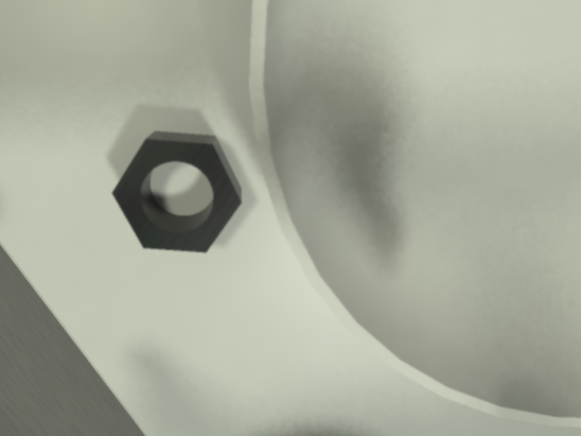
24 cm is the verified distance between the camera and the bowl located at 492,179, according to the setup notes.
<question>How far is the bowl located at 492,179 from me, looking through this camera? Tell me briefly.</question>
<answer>24 cm from the camera.</answer>
